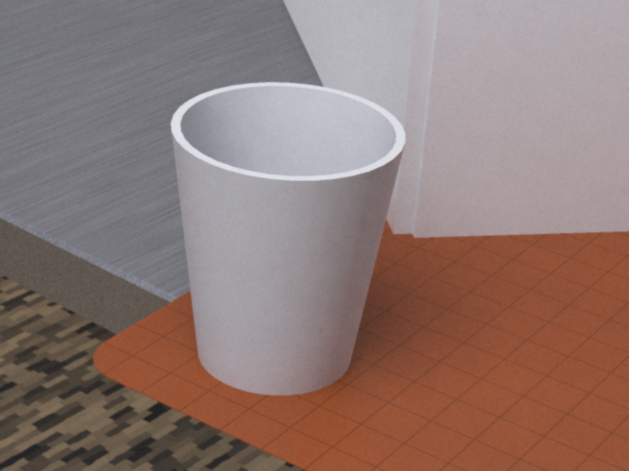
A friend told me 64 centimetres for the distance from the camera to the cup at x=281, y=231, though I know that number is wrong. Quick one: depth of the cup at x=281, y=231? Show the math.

Actual span: about 10.6 cm
Edges: (282, 82), (318, 389)
Span in pixels = sqrt((318 - 282)^2 + (389 - 82)^2) = 309 px
Focal length: about 1660 px
Distance from the camera = focal length * actual span / span in pixels = 1660 * 10.6 / 309 = 56.9 cm
